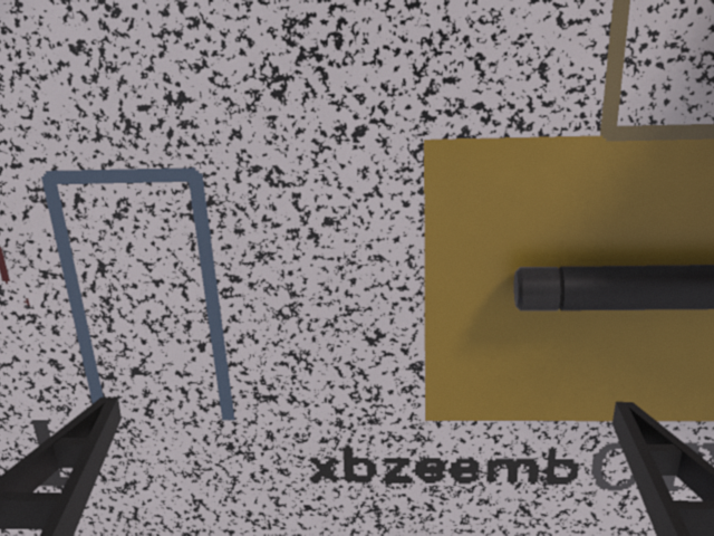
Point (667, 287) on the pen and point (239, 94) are 11 centimetres apart.
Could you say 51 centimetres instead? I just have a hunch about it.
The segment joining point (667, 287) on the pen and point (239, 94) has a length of 11 centimetres.
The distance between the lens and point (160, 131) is 20 centimetres.
